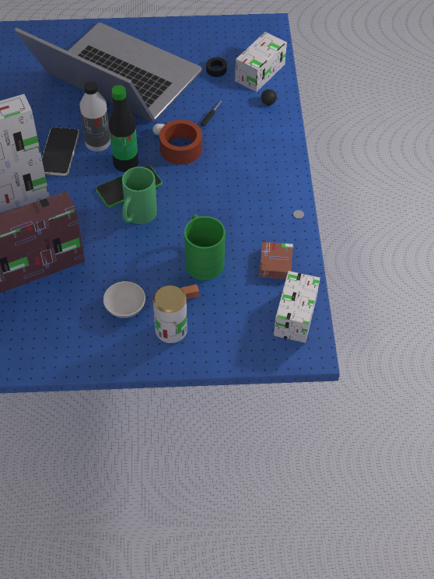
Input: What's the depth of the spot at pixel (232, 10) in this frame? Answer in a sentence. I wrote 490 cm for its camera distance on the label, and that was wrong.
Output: The distance from the camera to the spot at pixel (232, 10) is 353 cm.
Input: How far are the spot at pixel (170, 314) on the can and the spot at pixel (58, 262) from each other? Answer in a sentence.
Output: Measured in 3D, the distance from the spot at pixel (170, 314) on the can to the spot at pixel (58, 262) is 32 cm.
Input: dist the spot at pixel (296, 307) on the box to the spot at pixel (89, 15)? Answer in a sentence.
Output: Going straight from the spot at pixel (296, 307) on the box to the spot at pixel (89, 15) covers 202 cm.
